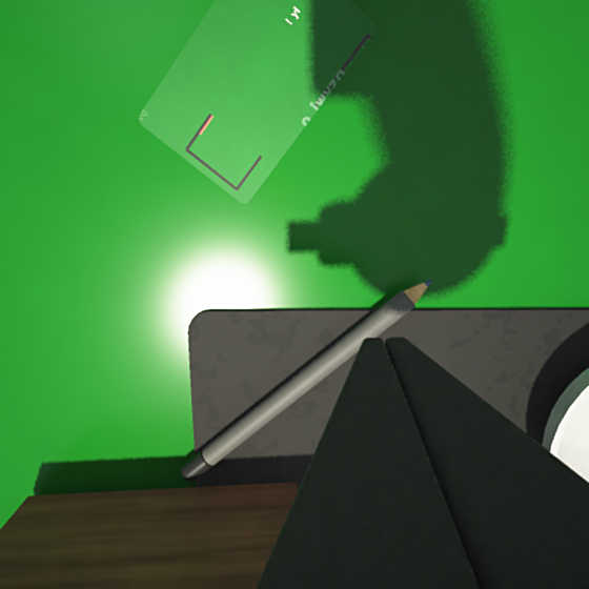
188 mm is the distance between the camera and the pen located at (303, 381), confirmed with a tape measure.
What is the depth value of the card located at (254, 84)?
about 167 mm
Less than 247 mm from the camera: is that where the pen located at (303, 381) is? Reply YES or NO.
YES
